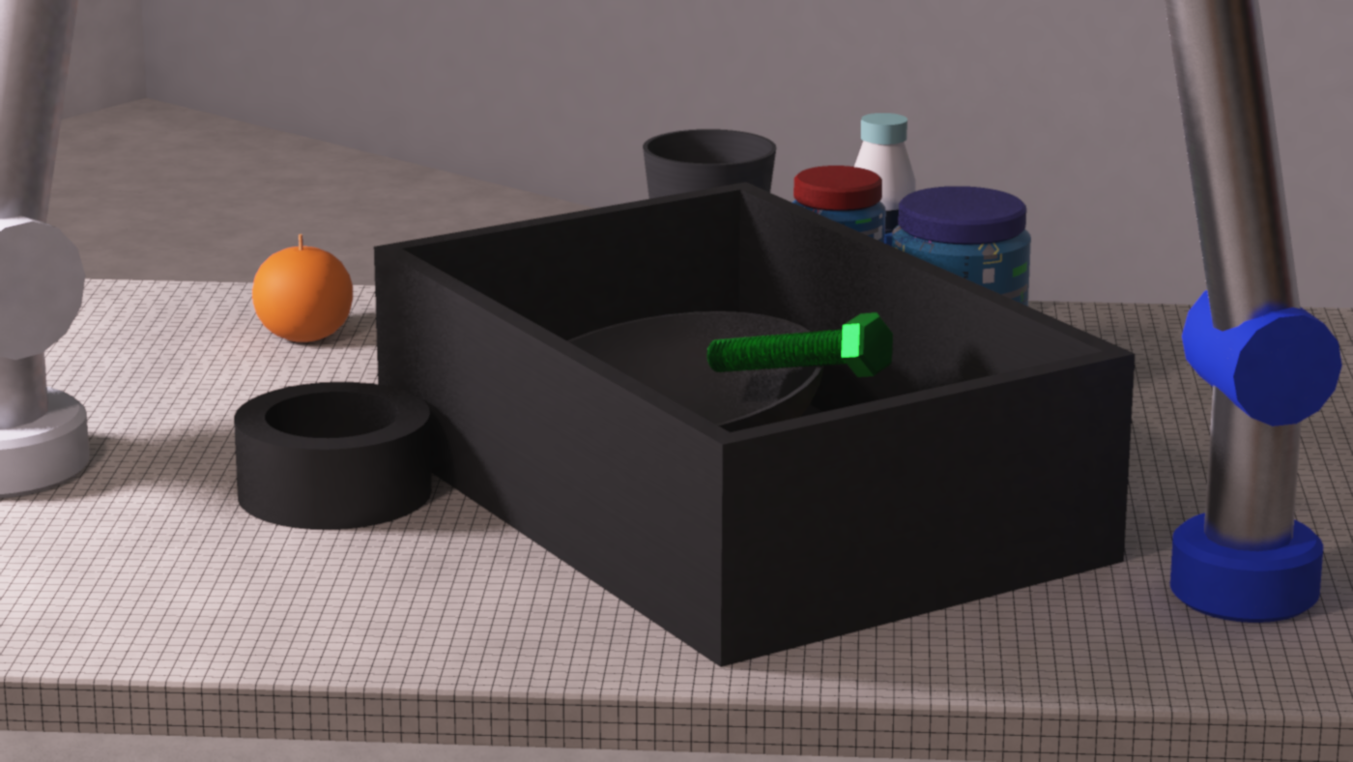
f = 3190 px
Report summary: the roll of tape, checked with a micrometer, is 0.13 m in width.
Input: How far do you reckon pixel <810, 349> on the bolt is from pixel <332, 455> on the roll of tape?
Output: It comes to 0.33 m.
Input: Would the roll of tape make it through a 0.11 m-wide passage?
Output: No
